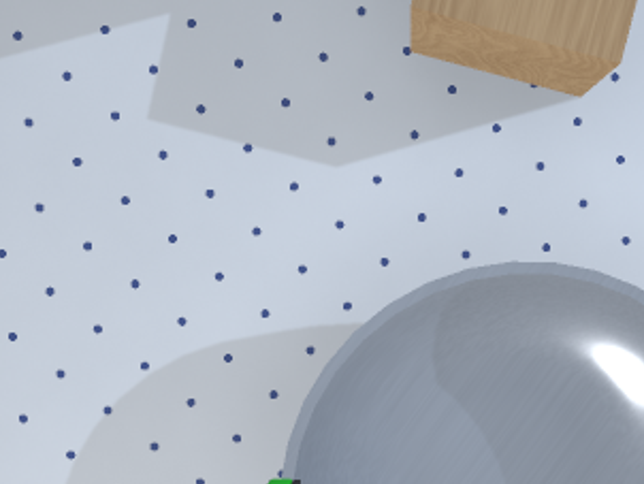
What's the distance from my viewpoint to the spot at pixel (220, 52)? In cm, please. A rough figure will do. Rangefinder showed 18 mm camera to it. About 18 centimetres, going by the photo. Is 18 mm a typo?
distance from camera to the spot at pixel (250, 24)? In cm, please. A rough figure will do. 18 centimetres
